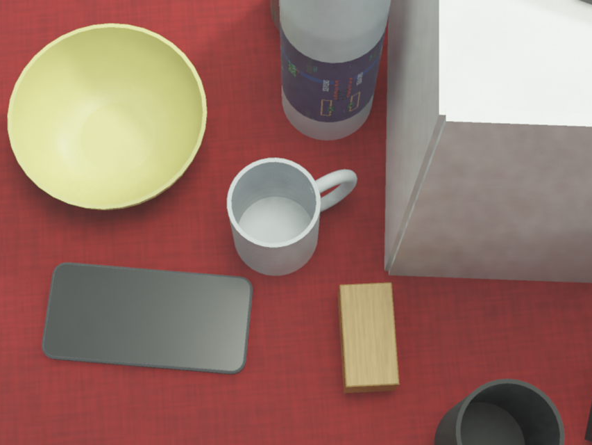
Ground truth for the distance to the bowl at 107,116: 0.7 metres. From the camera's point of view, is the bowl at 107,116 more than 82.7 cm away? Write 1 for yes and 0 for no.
0
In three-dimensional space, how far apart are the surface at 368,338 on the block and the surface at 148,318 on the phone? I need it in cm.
14 cm
